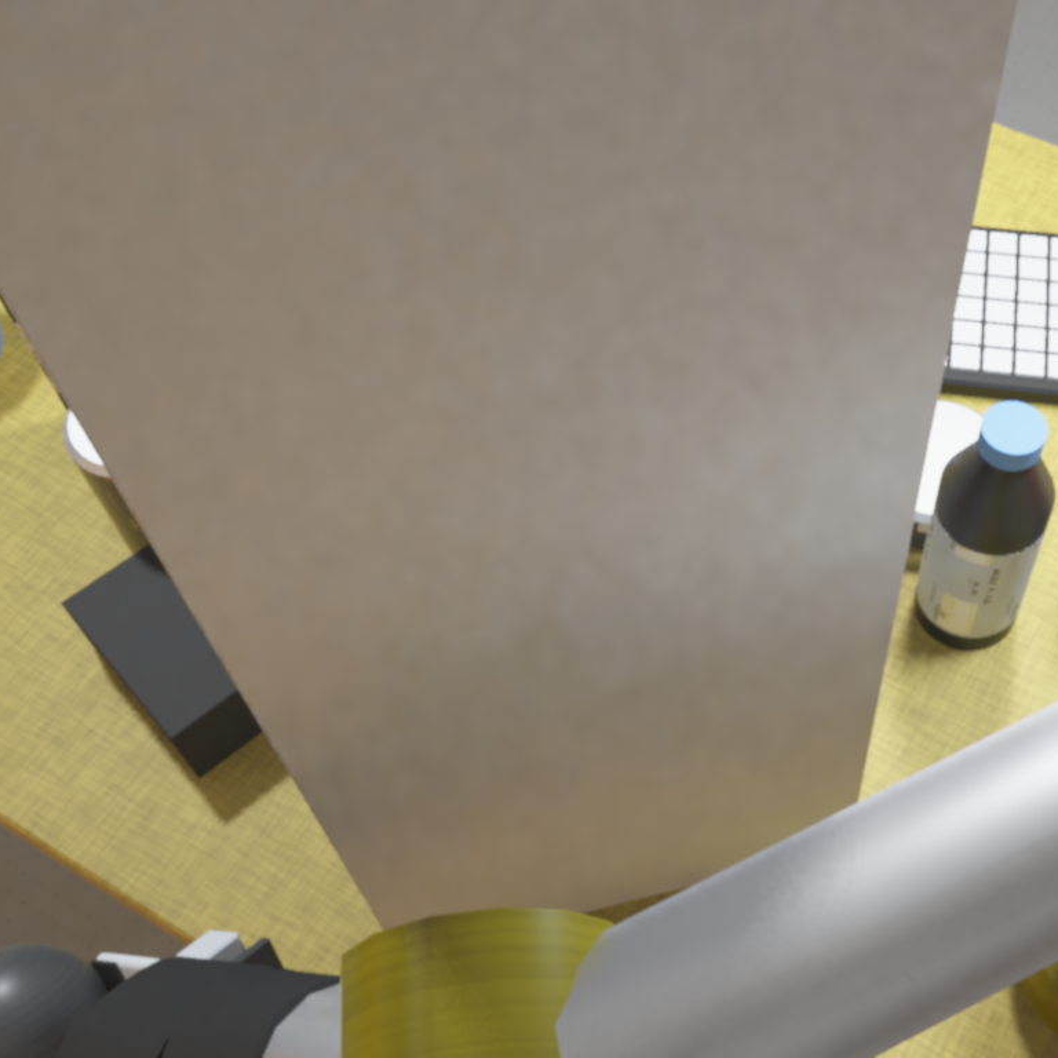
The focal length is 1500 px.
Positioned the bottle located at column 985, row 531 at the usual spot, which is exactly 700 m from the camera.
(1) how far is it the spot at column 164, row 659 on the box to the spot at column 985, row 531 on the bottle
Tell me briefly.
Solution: They're about 410 millimetres apart.
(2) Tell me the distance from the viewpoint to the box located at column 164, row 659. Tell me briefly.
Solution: The camera is 749 millimetres from the box located at column 164, row 659.
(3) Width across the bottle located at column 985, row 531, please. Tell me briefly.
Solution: I'd put it at 53 millimetres.
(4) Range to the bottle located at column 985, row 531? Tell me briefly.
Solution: About 705 millimetres, going by the photo. Is 700 m a typo?
